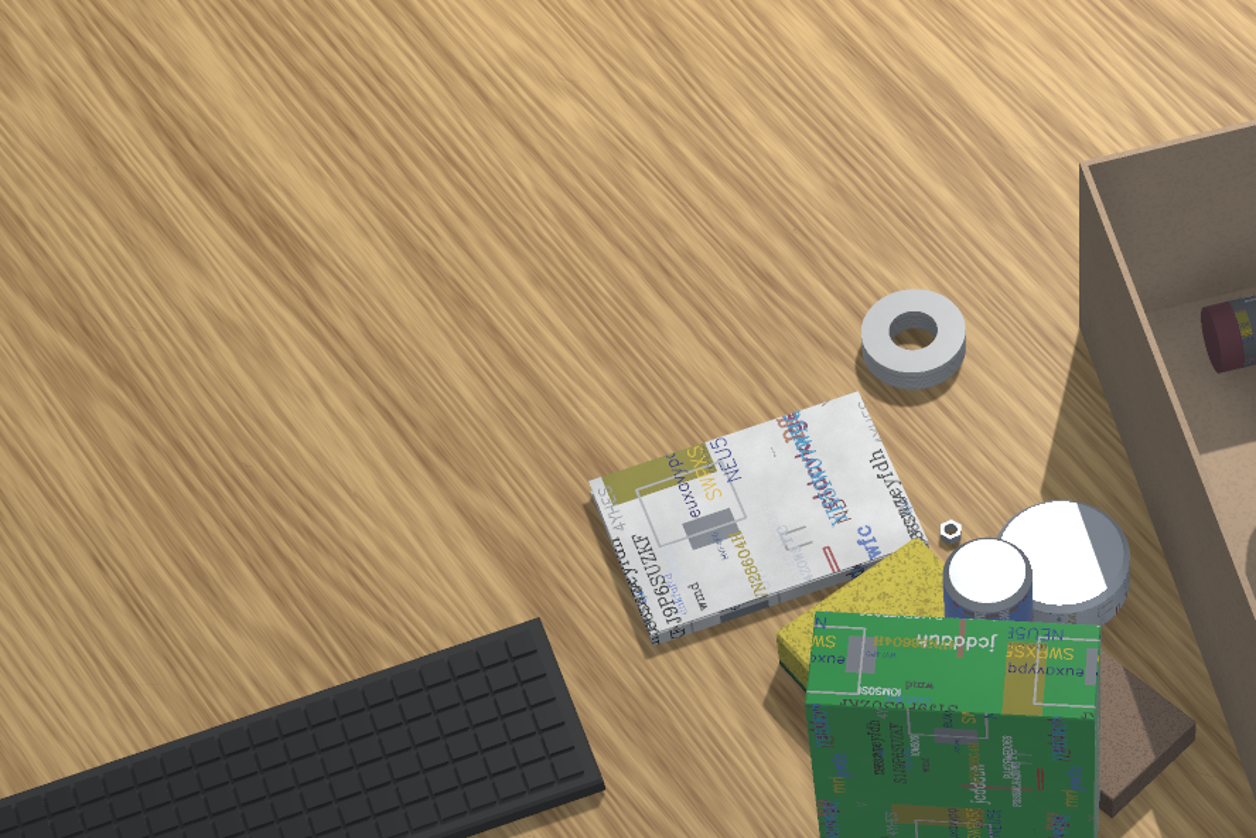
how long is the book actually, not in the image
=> The true length of the book, not its pixel size, is 0.19 meters.
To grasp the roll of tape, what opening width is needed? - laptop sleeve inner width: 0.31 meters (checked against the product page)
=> The physical width of the roll of tape comes out to 0.07 meters.
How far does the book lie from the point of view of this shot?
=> In camera coordinates, the book has a depth of 2.41 meters.
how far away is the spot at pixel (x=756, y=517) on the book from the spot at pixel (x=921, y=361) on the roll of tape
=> Measured in 3D, the distance from the spot at pixel (x=921, y=361) on the roll of tape to the spot at pixel (x=756, y=517) on the book is 0.16 meters.
